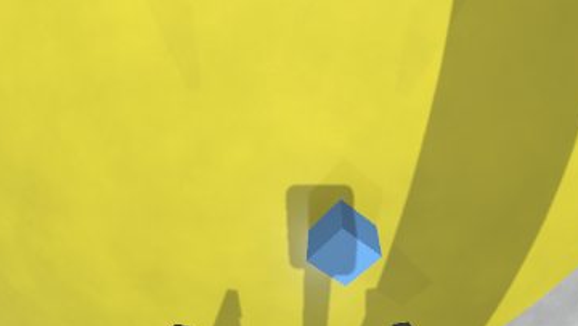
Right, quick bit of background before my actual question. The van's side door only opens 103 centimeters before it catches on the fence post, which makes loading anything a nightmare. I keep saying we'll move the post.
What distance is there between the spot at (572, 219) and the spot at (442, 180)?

9.8 centimeters

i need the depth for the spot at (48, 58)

16.2 centimeters

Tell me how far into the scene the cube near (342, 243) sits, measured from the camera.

16.1 centimeters

